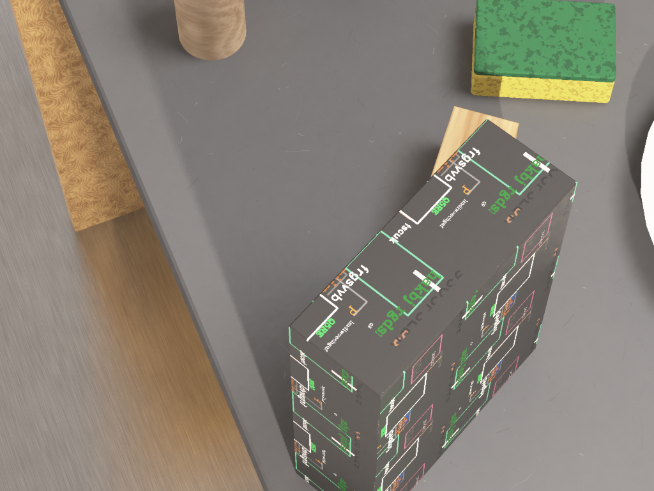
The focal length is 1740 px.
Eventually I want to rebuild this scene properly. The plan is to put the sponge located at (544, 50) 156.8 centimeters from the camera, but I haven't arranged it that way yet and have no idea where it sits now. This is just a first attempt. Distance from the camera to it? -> around 113 centimeters
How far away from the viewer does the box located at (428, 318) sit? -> around 84.8 centimeters
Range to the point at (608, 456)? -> around 103.4 centimeters
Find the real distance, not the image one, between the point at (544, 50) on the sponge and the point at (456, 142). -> around 10.2 centimeters
